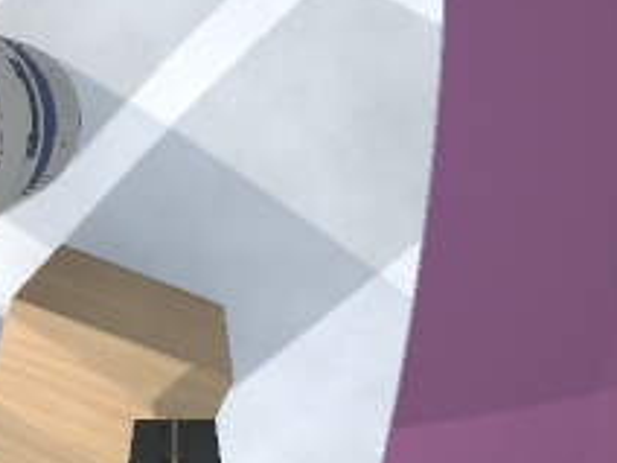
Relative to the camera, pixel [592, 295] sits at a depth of 119.9 centimeters.
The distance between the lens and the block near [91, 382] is 13.9 centimeters.
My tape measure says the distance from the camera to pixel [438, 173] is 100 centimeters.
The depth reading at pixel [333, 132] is 18.1 centimeters.
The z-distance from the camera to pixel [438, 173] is 100 centimeters.
